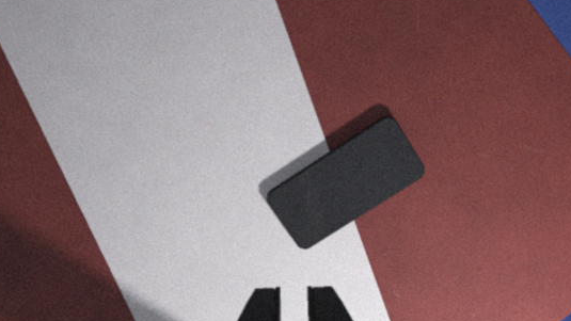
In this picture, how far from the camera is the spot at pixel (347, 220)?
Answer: 41.9cm.
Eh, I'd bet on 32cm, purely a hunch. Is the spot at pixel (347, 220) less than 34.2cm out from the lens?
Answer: No.
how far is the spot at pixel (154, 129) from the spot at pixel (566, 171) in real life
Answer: 42.8cm.
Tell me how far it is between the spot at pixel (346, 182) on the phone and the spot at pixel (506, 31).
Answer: 21.5cm.
